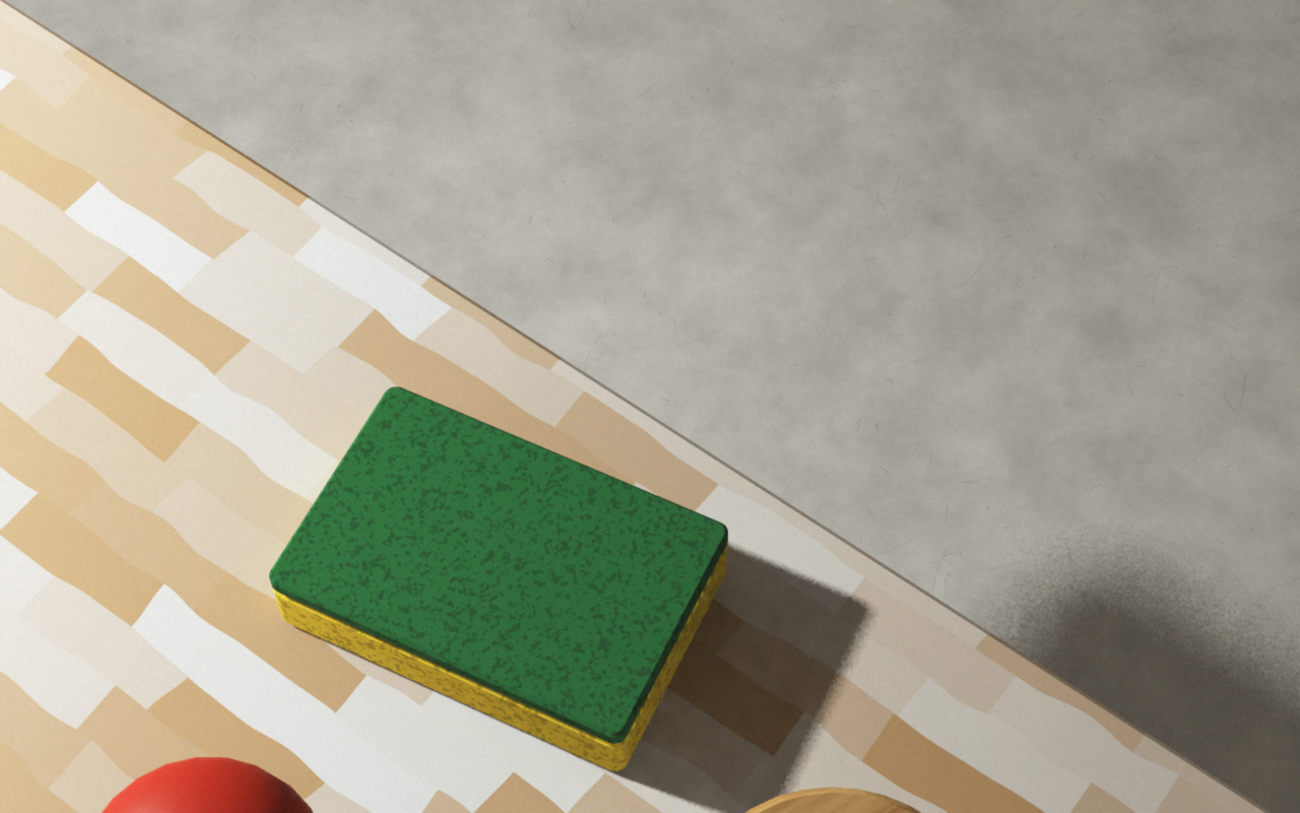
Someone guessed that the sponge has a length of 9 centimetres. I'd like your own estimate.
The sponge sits 57.1 centimetres from the camera.
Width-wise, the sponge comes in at 7.3 centimetres.
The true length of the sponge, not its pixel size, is 10.9 centimetres.
